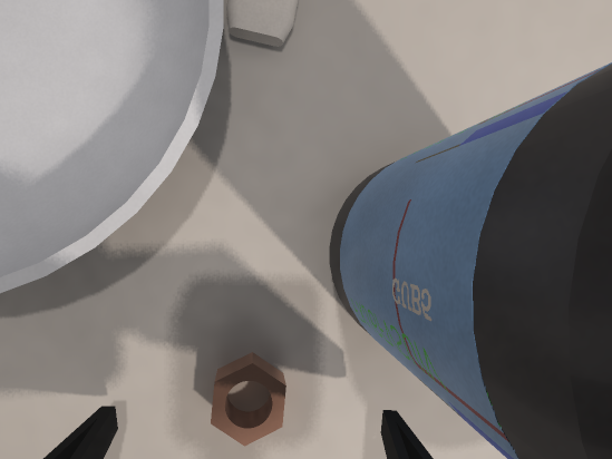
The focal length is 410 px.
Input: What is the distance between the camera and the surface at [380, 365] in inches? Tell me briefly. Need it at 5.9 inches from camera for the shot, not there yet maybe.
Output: Around 5 inches.
